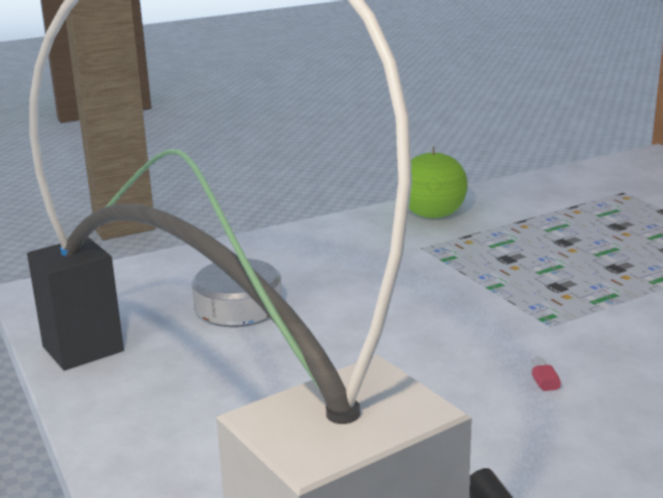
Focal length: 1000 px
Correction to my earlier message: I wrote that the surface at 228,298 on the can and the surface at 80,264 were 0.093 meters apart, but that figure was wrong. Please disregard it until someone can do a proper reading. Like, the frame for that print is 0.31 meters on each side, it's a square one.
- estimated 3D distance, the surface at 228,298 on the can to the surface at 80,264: 0.142 meters.
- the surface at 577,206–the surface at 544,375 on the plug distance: 0.405 meters.
